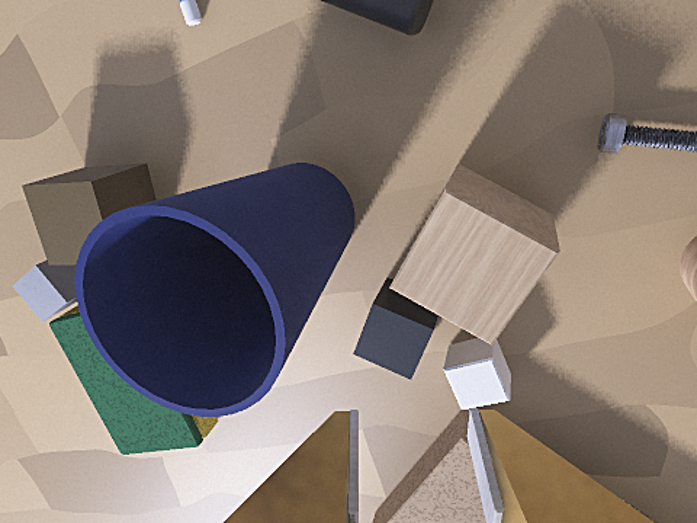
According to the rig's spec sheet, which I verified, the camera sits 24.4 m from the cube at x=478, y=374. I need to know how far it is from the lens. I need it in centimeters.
That 24.4 m doesn't fit this picture. I'd estimate 24.4 centimeters.

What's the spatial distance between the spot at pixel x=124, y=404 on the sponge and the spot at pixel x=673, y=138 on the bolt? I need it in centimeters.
About 31.4 centimeters.

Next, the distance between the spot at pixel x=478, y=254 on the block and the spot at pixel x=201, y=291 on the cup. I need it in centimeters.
roughly 11.4 centimeters

